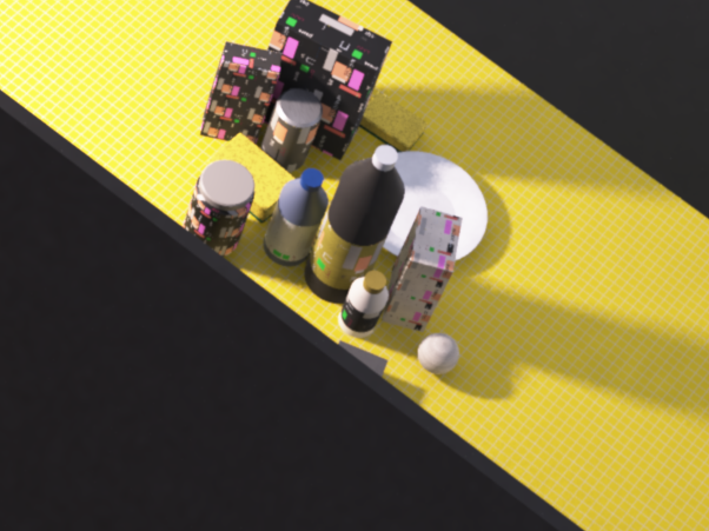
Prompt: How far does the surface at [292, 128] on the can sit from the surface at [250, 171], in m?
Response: 0.09 metres

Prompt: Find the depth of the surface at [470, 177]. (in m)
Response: 3.7 metres

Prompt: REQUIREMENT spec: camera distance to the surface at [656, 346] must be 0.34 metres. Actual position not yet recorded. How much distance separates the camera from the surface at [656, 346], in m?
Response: 3.65 metres

